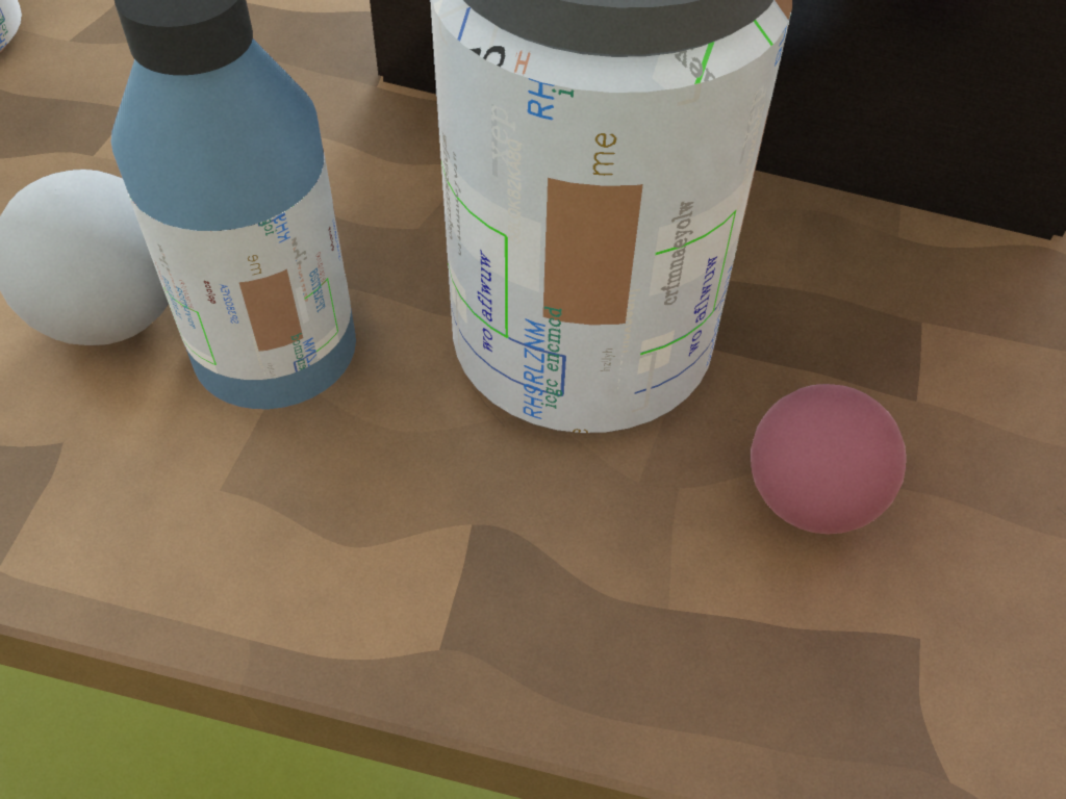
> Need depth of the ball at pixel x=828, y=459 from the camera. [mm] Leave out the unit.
280
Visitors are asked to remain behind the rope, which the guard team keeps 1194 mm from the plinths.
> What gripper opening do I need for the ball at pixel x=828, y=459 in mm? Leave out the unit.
41
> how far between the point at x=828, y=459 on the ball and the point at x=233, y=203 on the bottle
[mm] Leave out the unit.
169
